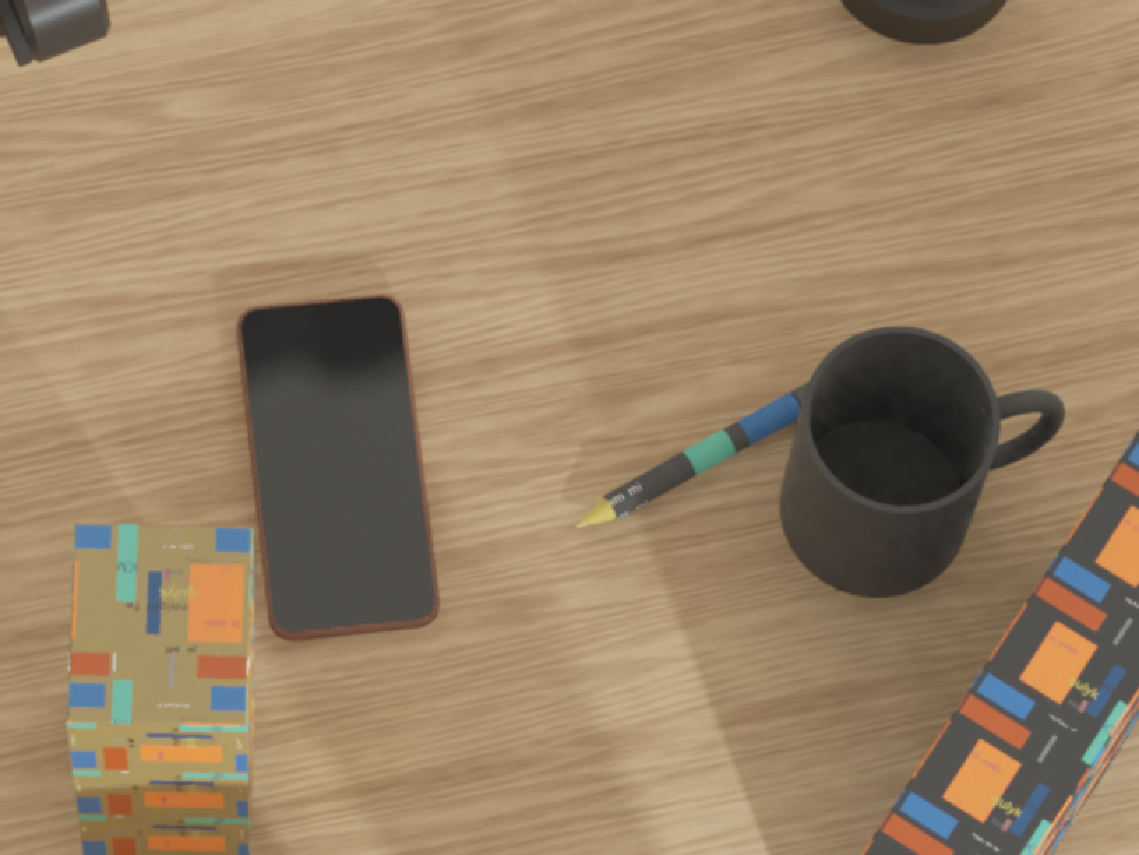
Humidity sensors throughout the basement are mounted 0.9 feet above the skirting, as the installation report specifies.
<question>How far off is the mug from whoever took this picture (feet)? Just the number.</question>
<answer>7.9</answer>
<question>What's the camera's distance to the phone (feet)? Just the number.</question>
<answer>7.8</answer>
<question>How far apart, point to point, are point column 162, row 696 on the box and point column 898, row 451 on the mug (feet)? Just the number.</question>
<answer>1.4</answer>
